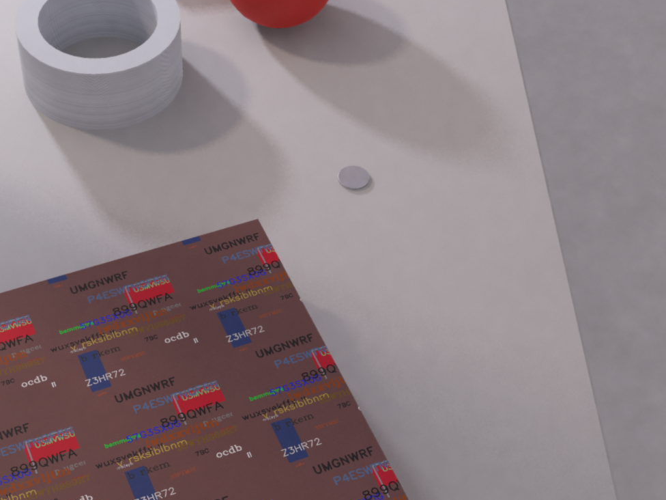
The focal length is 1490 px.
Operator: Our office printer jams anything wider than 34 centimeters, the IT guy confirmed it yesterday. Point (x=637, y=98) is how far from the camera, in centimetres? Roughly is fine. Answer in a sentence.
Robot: Point (x=637, y=98) sits about 222 centimeters away.
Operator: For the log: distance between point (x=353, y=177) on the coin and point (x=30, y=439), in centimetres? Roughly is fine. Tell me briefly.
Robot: Somewhere around 29 centimeters.
